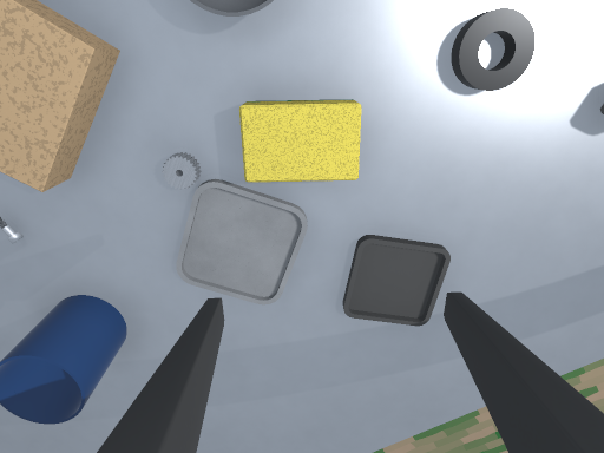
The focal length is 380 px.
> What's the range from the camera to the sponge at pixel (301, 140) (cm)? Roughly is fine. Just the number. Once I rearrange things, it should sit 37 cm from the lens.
34
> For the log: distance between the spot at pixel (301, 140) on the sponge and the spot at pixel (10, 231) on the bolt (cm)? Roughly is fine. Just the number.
33
